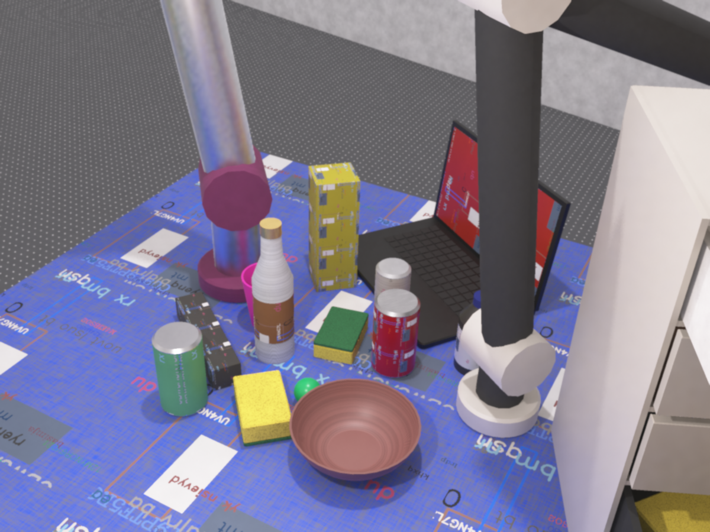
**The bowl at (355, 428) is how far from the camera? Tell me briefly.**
Depth: 44.1in.

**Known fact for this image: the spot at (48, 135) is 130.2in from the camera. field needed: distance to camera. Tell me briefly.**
Based on your figure, 130.2in.

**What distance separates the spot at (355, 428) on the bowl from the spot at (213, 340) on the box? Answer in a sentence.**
I get 9.5in.

